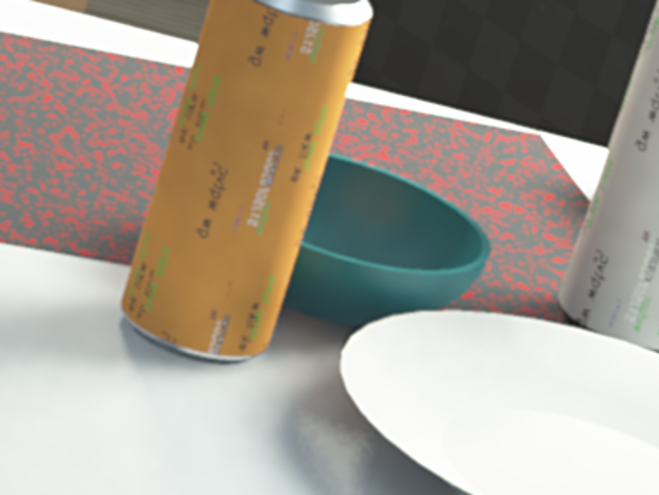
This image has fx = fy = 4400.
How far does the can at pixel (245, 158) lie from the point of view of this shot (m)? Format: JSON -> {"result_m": 1.47}
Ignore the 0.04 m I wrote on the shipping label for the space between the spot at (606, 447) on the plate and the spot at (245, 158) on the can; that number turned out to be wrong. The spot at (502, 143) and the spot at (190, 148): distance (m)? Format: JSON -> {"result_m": 0.35}
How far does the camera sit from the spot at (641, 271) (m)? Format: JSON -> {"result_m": 1.61}
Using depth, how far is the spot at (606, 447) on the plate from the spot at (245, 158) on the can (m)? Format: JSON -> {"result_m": 0.17}
